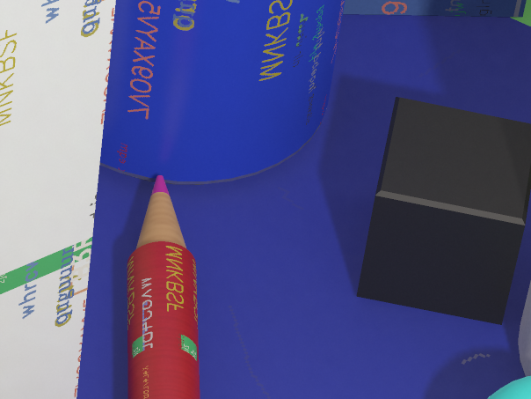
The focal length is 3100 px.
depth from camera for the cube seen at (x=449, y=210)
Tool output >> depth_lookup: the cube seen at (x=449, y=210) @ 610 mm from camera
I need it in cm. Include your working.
Depth ≈ 61.0 cm (from the question)
No estimate is needed, so the answer is 61.0 cm.
